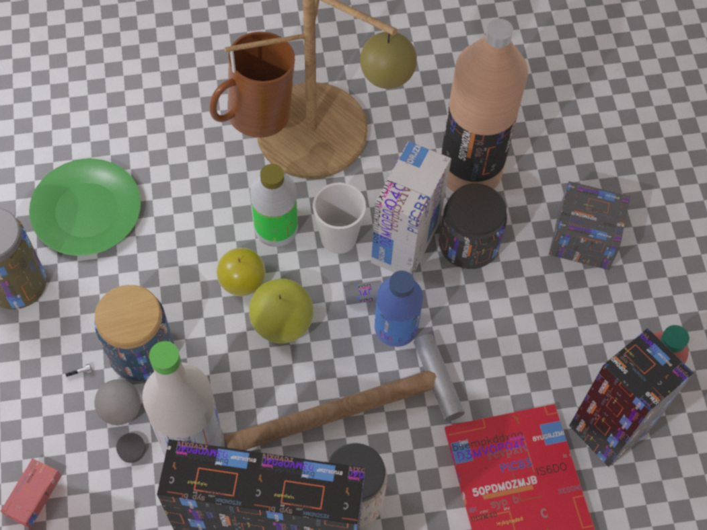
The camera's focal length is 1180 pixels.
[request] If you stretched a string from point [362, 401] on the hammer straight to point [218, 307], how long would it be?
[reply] Around 23 cm.
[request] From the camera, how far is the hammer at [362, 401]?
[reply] Around 146 cm.
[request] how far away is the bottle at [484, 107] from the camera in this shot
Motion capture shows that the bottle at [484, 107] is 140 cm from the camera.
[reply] 140 cm.
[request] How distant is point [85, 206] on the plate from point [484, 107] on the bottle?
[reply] Around 55 cm.
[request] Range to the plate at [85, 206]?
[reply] Around 156 cm.
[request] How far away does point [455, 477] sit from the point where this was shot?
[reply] Around 141 cm.
